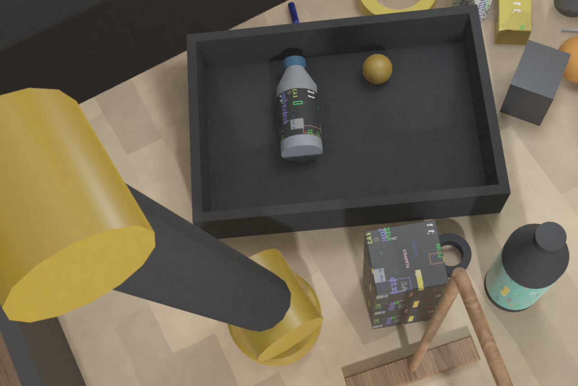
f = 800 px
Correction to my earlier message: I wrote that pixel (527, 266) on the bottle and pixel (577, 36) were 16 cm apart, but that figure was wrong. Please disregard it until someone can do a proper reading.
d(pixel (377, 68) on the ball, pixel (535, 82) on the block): 20 cm.
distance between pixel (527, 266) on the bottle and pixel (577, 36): 37 cm.
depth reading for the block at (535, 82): 99 cm.
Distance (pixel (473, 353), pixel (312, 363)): 19 cm.
